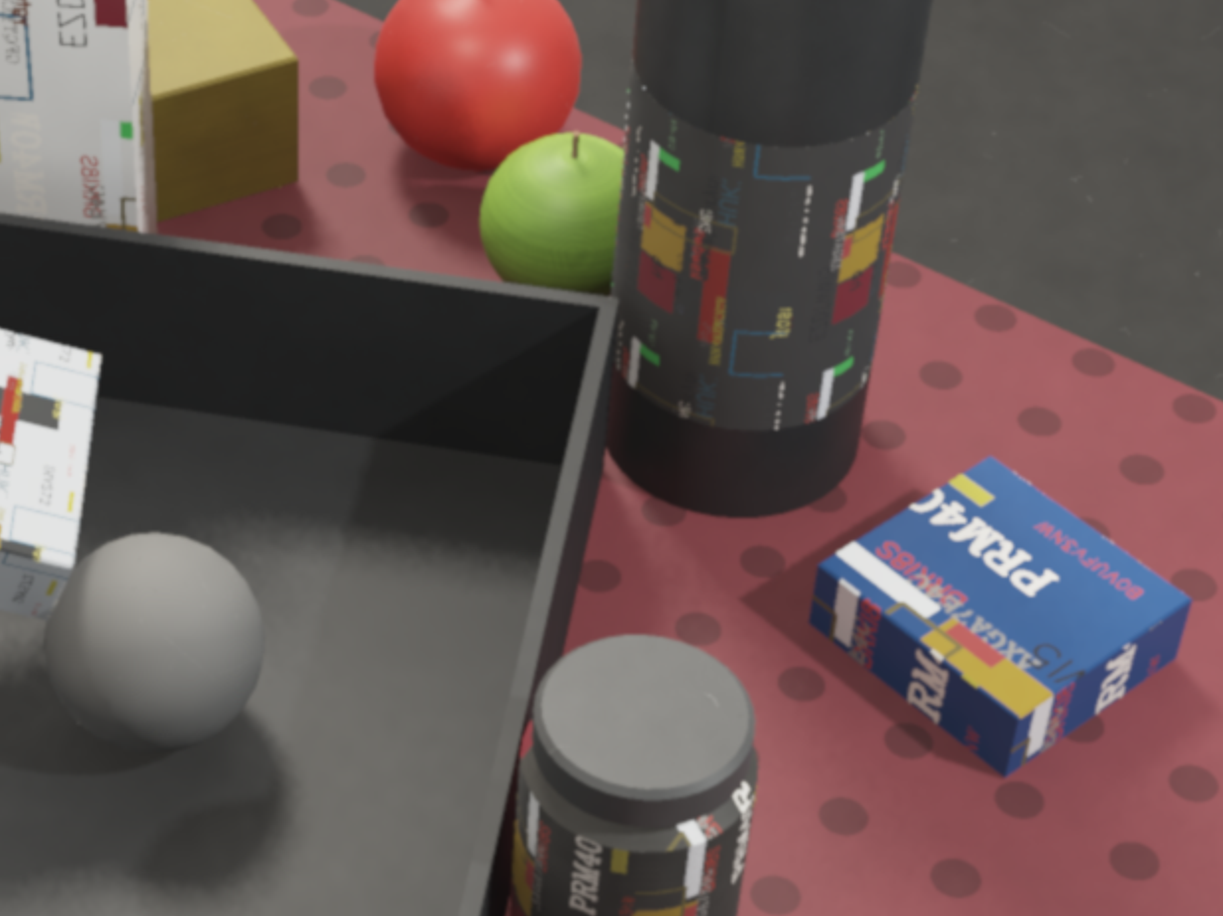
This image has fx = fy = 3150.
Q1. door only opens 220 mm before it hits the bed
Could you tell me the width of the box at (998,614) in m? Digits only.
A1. 0.089

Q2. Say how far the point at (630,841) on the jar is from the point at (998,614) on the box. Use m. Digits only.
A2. 0.206

